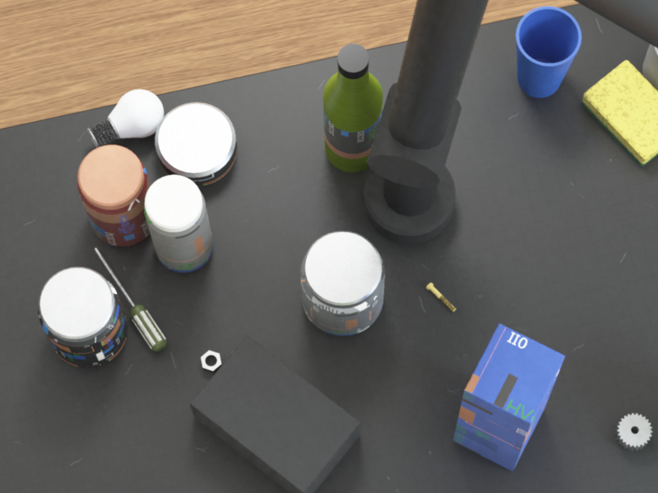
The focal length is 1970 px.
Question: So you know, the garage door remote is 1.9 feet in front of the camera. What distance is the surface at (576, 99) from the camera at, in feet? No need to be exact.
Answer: It's about 7 feet away.

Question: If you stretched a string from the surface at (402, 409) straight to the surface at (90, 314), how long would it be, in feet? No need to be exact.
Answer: I get 1 foot.

